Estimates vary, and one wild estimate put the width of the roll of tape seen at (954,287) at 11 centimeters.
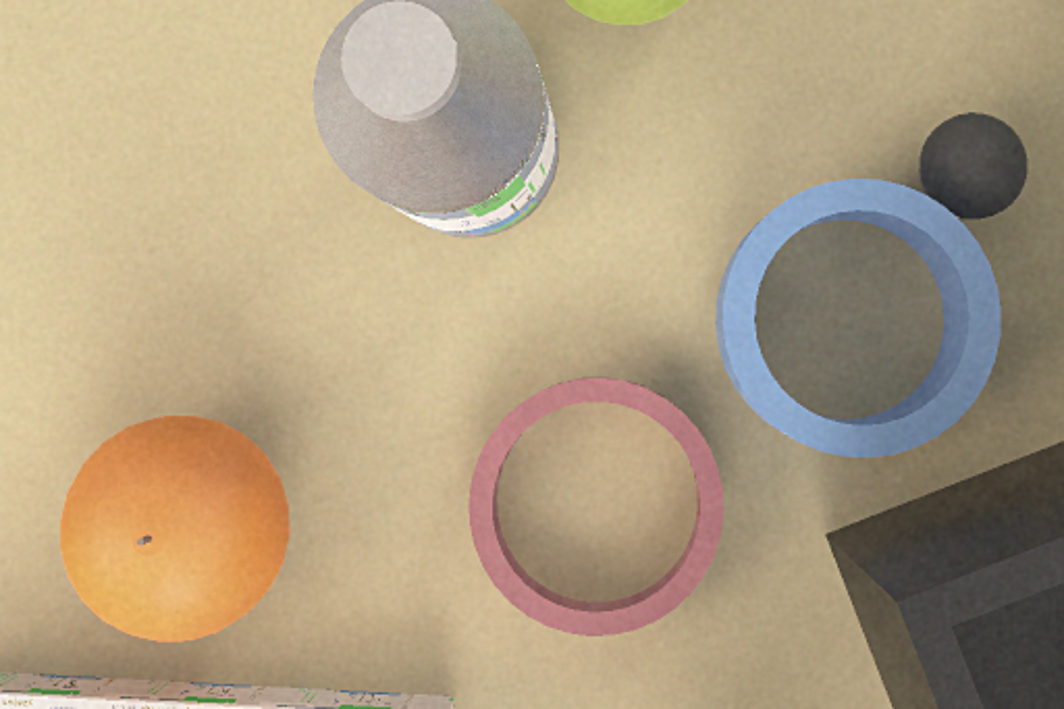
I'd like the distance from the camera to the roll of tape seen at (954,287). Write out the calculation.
True span ≈ 9.8 cm
Edges: (762, 221), (959, 418)
Apparent span = √((959 − 762)² + (418 − 221)²) = 279 px
Focal length ≈ 1720 px
Distance from the camera = focal length × true span ÷ apparent span = 1720 × 9.8 ÷ 279 = 60.4 cm
